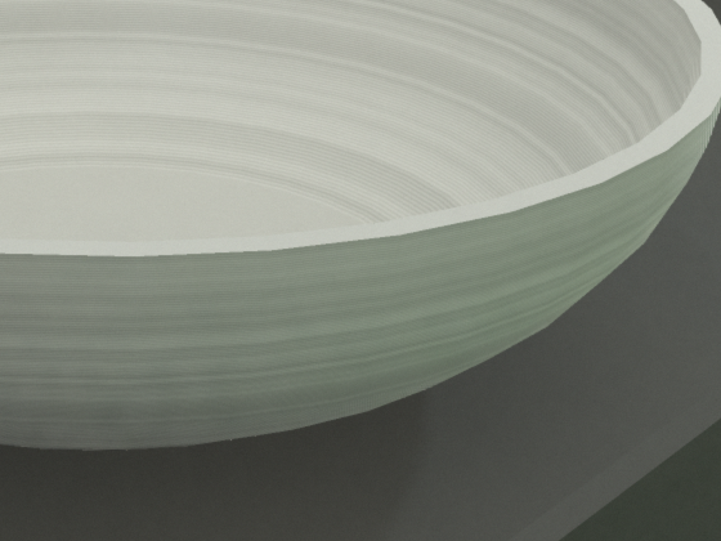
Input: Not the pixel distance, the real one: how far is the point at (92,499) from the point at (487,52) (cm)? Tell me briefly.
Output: 8.9 cm or so.
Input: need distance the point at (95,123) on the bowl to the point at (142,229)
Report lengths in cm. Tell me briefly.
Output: Estimated: 2.7 cm.
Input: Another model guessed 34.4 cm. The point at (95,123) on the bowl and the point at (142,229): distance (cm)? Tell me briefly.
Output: I get 2.7 cm.
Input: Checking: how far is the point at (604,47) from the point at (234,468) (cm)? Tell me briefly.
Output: Estimated: 7.3 cm.
